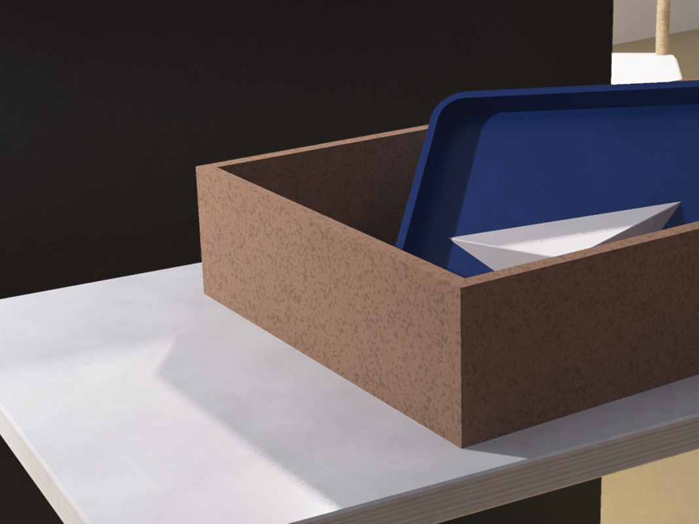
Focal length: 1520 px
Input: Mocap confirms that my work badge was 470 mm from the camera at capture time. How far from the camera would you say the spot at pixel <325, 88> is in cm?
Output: 177.7 centimeters
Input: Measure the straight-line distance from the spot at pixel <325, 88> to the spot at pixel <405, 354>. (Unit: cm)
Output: 72.4 centimeters
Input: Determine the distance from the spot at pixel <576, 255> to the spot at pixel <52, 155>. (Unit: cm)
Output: 74.8 centimeters
